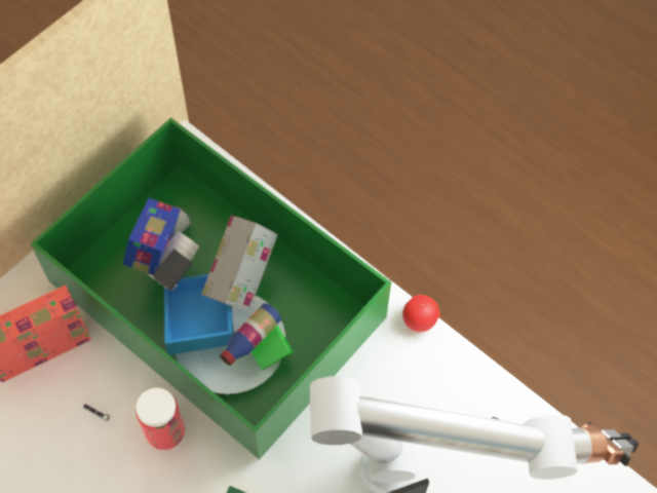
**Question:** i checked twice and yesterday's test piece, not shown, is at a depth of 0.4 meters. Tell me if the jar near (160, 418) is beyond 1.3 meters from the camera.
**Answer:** yes

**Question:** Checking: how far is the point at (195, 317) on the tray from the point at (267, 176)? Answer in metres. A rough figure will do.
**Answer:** 1 meter

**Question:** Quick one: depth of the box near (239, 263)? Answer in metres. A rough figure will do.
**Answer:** 2.1 meters

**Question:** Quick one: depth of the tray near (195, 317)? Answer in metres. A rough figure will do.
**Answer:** 2.2 meters

